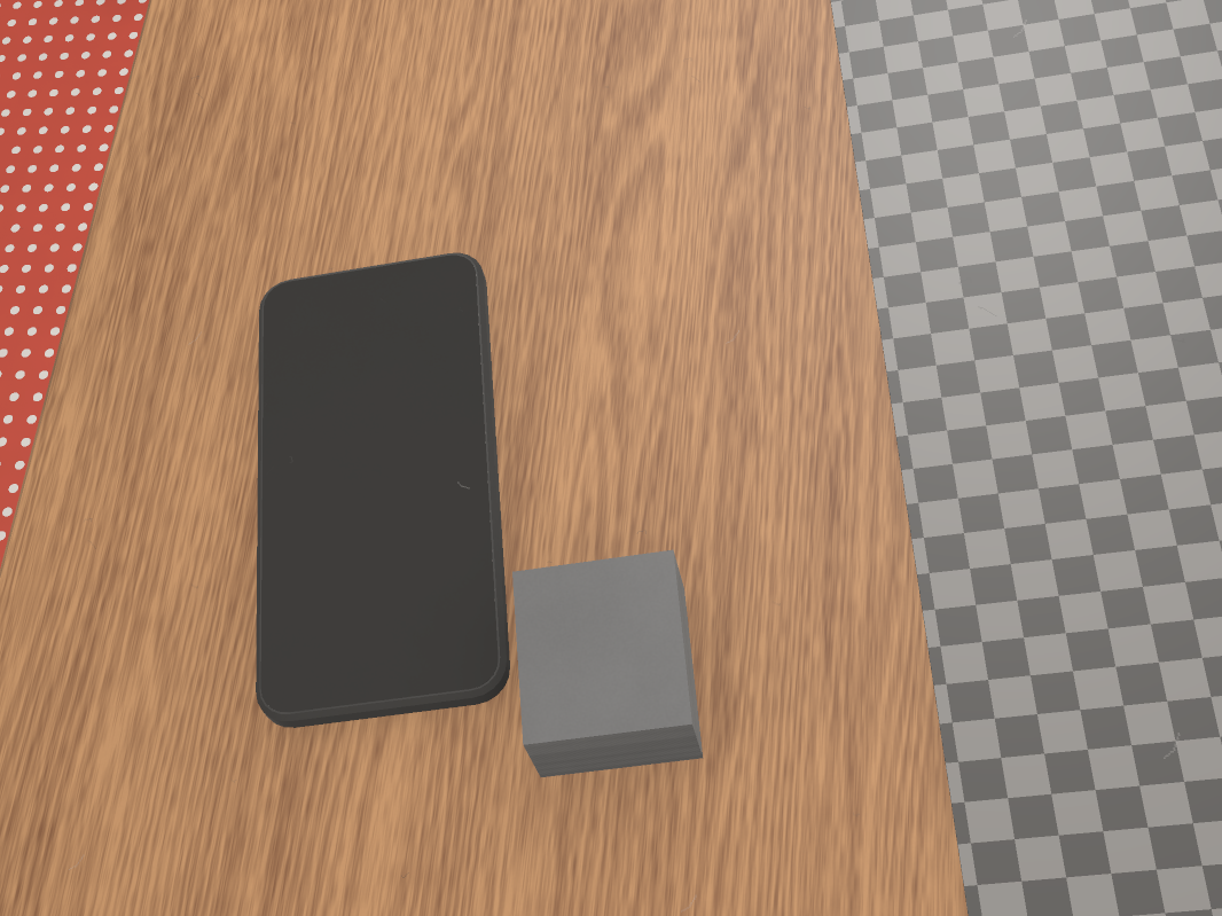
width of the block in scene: 1.8 in
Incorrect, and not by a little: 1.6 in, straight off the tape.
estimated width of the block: 1.6 in
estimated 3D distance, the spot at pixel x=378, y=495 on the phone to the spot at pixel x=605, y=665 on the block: 3.4 in
